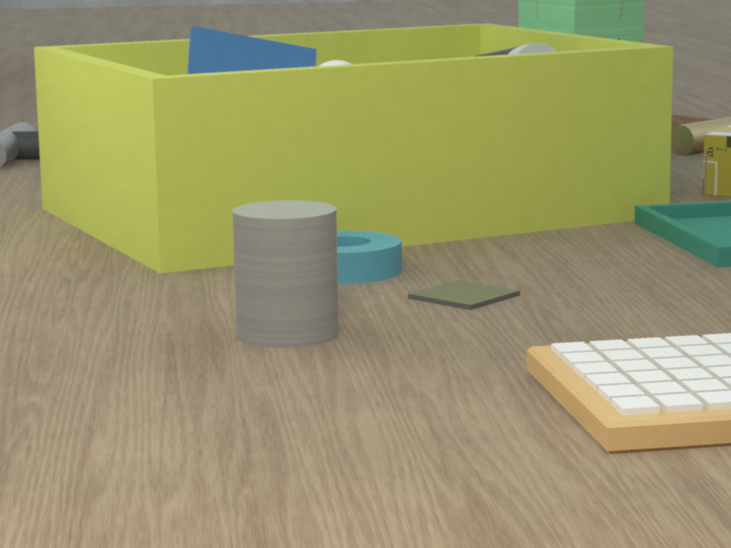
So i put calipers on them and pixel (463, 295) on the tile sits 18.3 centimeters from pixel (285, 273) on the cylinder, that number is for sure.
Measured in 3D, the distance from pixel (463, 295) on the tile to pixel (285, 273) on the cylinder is 18.3 centimeters.
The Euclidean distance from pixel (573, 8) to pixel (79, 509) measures 105.2 centimeters.
